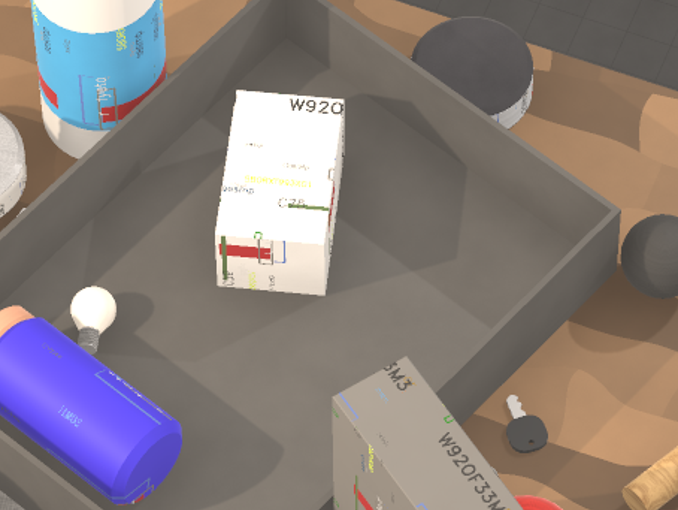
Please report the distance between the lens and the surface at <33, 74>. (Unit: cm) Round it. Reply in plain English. Seen from the camera, the surface at <33, 74> lies at a depth of 346cm.
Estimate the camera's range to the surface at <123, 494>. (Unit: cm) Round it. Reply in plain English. Measured from the camera, the surface at <123, 494> is 323cm away.
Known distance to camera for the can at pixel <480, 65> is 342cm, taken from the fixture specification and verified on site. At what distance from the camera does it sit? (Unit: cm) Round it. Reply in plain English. The distance between the lens and the can at pixel <480, 65> is 342cm.
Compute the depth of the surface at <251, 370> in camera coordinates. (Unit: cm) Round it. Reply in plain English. The surface at <251, 370> has a depth from the camera of 332cm.
